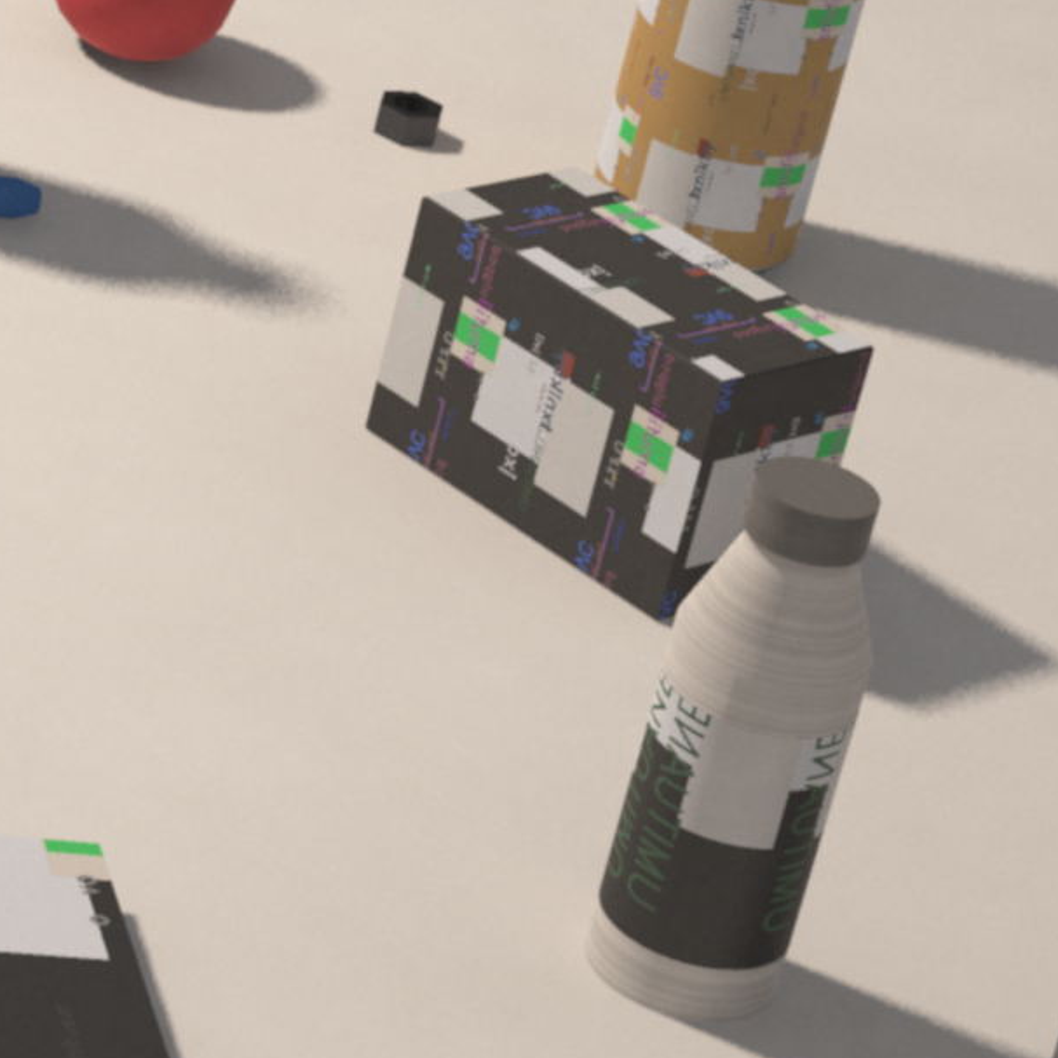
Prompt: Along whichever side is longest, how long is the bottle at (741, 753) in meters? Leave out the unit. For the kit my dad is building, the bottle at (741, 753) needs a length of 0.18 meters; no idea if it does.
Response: 0.14

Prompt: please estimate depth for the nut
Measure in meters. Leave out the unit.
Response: 1.87

